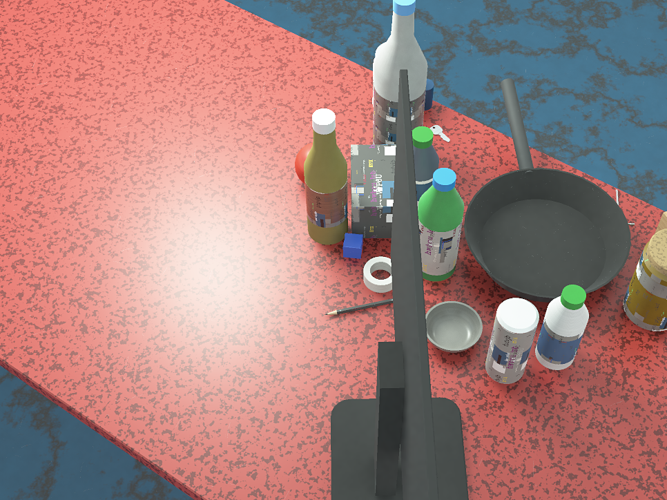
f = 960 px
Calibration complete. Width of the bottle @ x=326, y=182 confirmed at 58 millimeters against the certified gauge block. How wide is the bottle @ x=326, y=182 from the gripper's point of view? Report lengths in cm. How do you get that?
Actual span = 5.8 cm (from the question)
No estimate is needed, so the answer is 5.8 cm.
